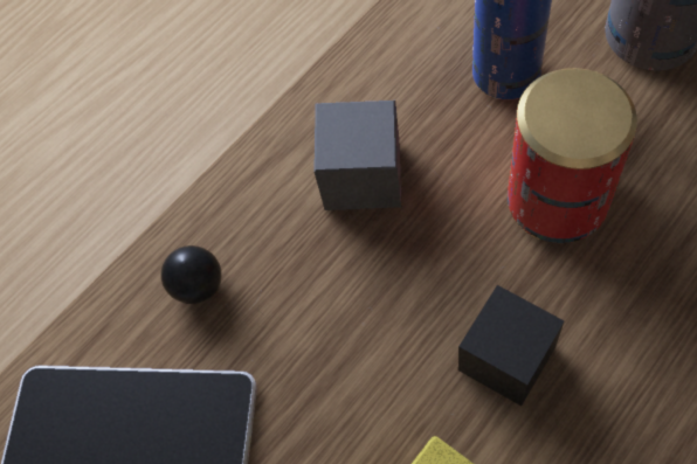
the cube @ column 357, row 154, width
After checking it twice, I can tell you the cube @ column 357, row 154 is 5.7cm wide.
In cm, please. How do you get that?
Real span = 5.7 cm (your figure)
There's nothing to calculate: the width is 5.7 cm.
